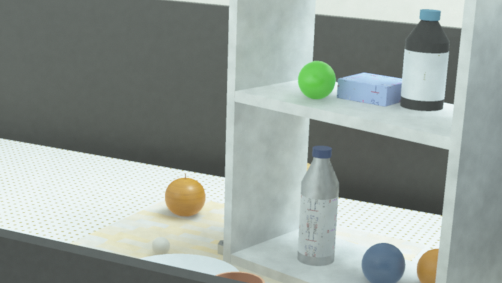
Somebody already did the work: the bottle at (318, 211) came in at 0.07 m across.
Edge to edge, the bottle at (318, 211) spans 0.07 m.
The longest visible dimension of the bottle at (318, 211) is 0.23 m.
